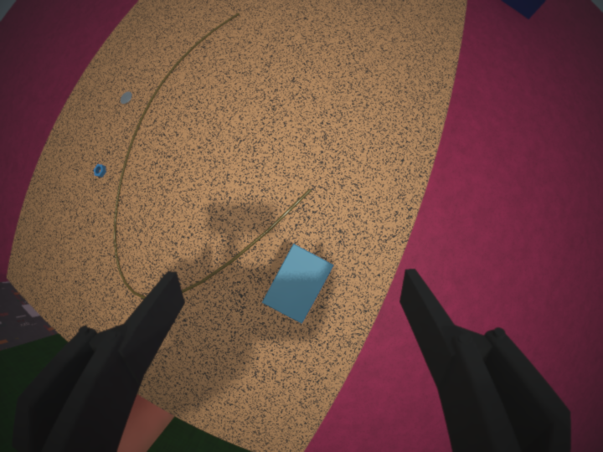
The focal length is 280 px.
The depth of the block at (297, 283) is 23.7 cm.
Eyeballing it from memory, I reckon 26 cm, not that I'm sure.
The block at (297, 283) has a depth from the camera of 23.7 cm.
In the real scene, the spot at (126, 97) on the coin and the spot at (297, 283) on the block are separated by 34.9 cm, point to point.
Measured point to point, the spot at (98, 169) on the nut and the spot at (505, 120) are 167.7 cm apart.
